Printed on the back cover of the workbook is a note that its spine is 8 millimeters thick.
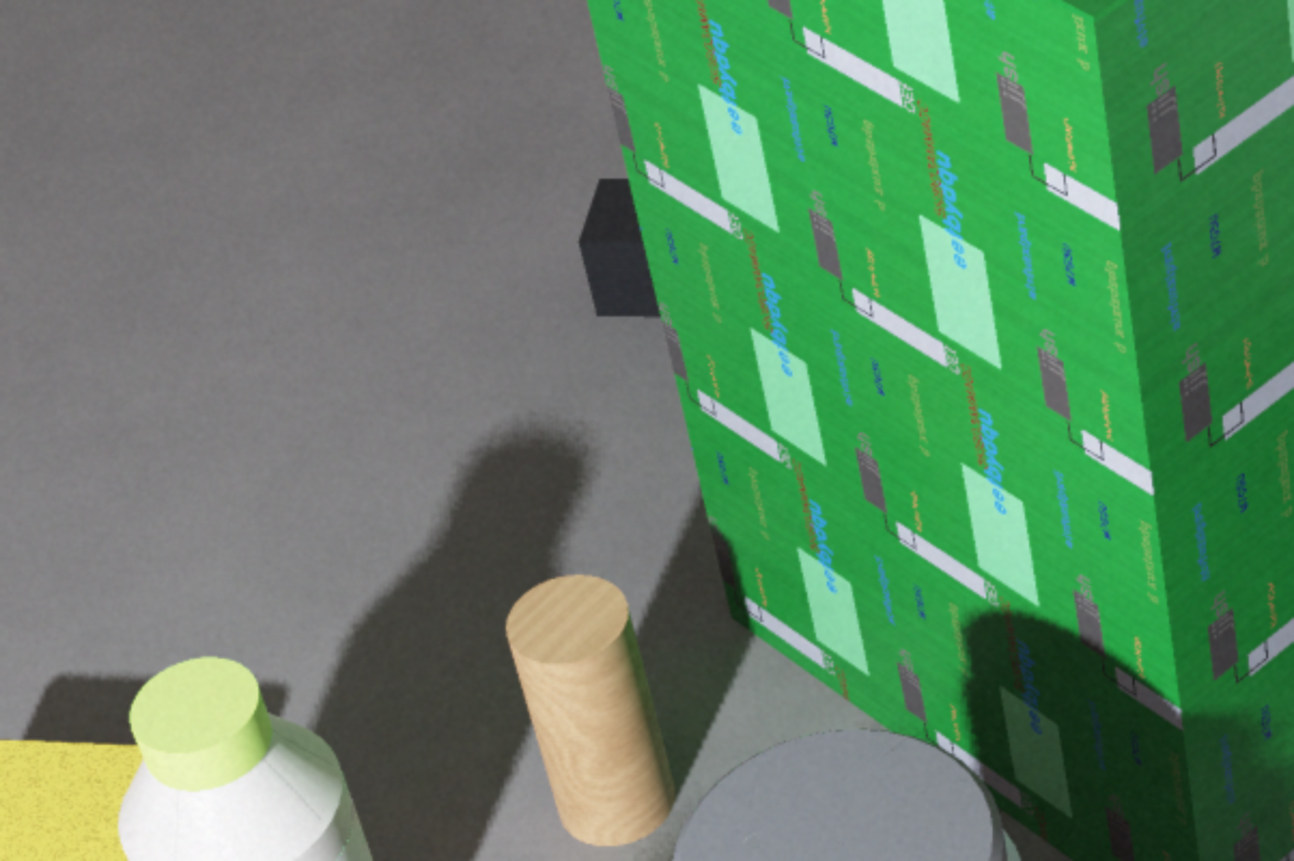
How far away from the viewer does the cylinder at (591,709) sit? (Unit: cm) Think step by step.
Actual size ≈ 2.9 cm
Opposite edges: (535, 726), (649, 694)
Size in pixels = √((649 − 535)² + (726 − 694)²) = 118 px
Focal length ≈ 3950 px
Distance from the camera = focal length × actual size / size in pixels = 3950 × 2.9 / 118 = 97.1 cm
